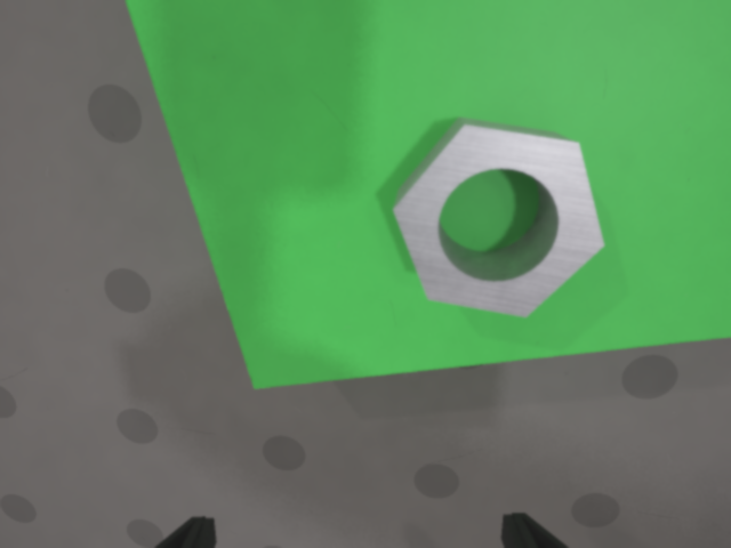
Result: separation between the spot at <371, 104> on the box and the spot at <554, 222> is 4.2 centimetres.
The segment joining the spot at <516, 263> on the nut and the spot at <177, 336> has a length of 12.1 centimetres.
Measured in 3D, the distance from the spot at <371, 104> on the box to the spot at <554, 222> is 4.2 centimetres.
